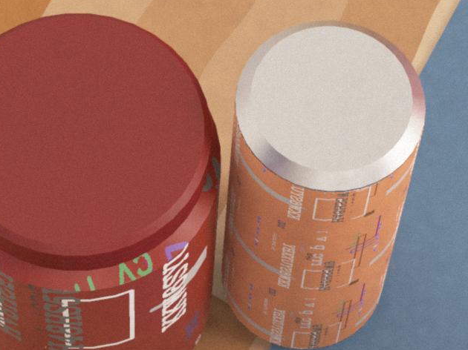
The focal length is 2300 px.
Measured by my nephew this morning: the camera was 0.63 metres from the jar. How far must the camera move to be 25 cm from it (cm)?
That would be 38 cm.
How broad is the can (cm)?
5.2 cm
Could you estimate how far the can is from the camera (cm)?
The depth is 62.9 cm.
